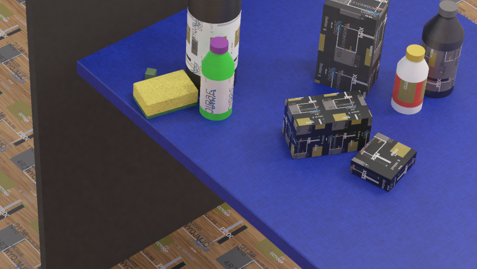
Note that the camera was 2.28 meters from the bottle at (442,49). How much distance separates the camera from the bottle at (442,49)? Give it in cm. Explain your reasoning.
Distance = 228.0 cm (as stated)
No estimate is needed, so the answer is 228.0 cm.
